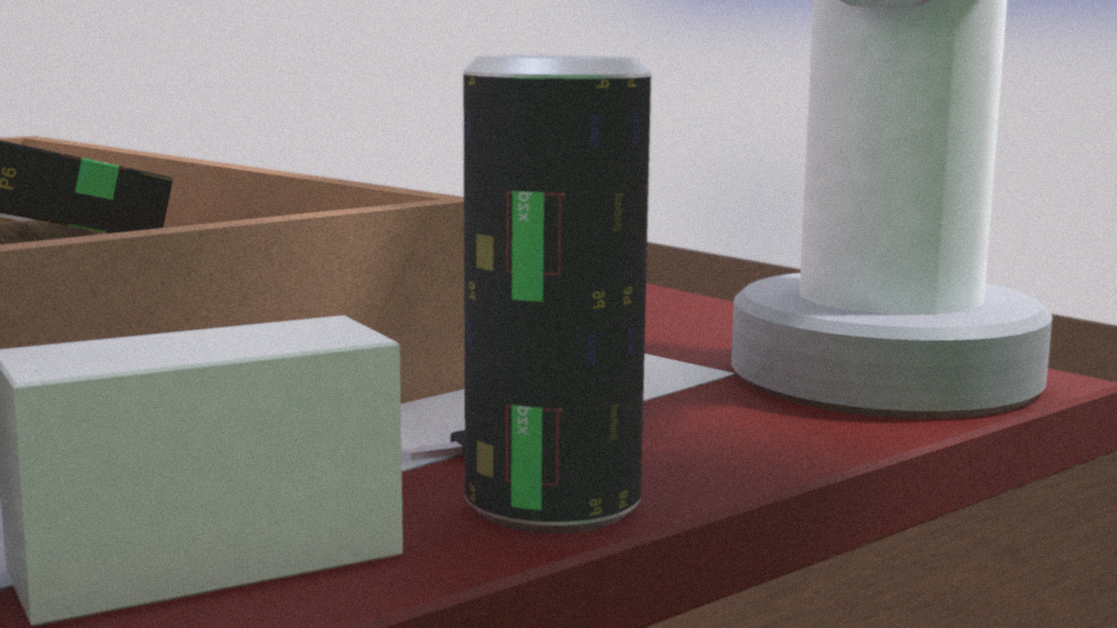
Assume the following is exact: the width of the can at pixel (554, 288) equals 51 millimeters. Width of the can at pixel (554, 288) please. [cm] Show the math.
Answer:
Actual size = 5.1 cm (from the question)
No estimate is needed, so the answer is 5.1 cm.
